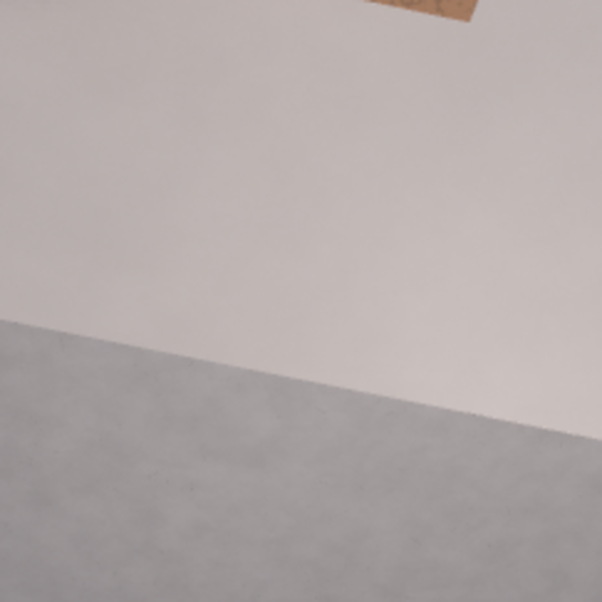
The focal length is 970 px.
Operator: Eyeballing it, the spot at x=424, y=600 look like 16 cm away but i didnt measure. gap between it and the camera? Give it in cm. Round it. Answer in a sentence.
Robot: The camera sees the spot at x=424, y=600 at a depth of 197 cm.
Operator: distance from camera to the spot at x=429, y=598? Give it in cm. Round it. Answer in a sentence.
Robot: Relative to the camera, the spot at x=429, y=598 sits at a depth of 197 cm.
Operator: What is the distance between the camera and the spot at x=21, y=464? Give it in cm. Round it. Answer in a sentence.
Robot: The spot at x=21, y=464 has a depth from the camera of 165 cm.
